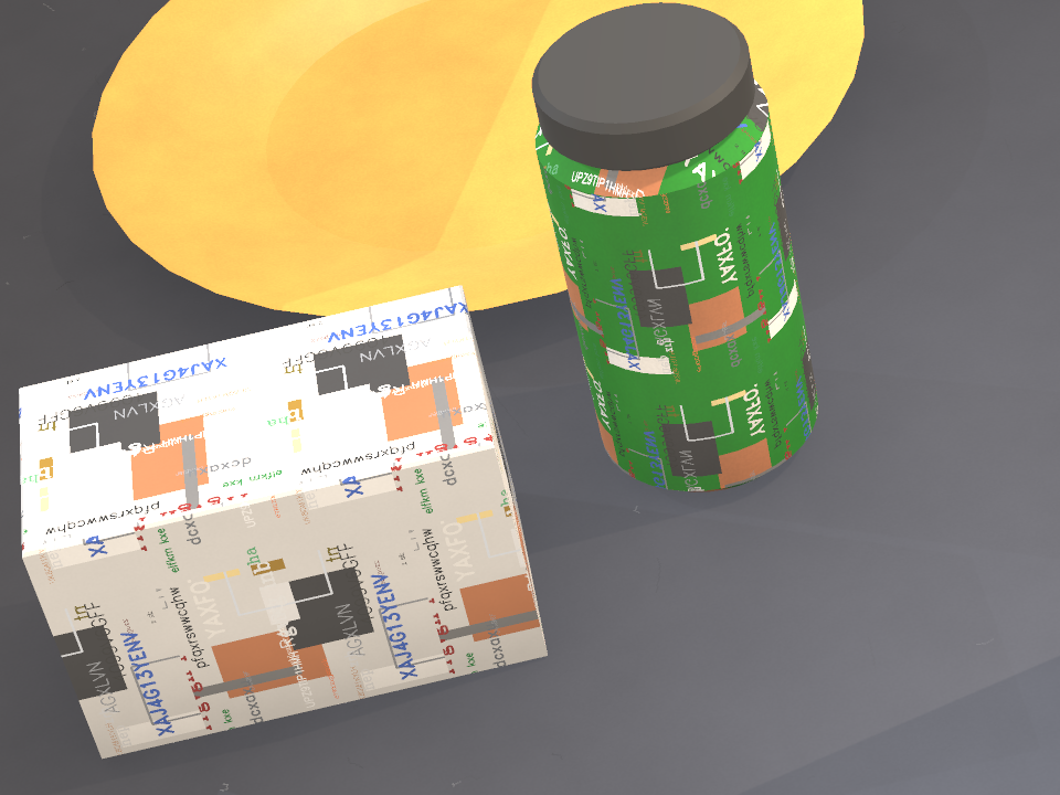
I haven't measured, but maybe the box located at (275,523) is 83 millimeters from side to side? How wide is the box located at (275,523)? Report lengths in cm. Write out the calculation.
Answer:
Distance ≈ 81.0 cm
Edges: (31, 580), (508, 469)
Span in the image = √((508 − 31)² + (580 − 469)²) = 490 px
Focal length ≈ 3210 px
Physical span = distance × span in the image / focal length = 81.0 × 490 / 3210 = 12.4 cm
